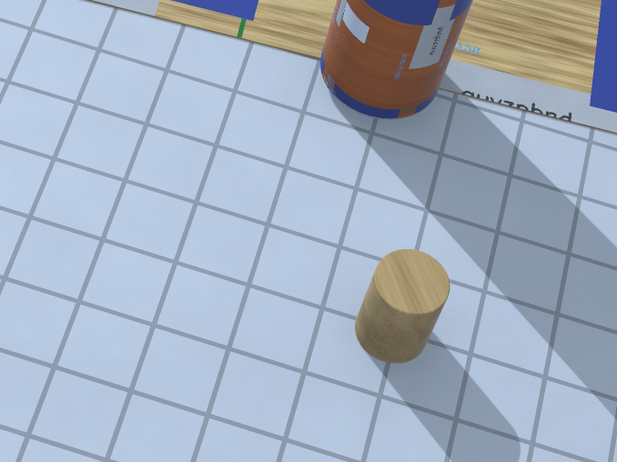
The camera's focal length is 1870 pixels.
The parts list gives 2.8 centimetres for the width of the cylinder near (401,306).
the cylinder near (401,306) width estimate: 2.8 centimetres
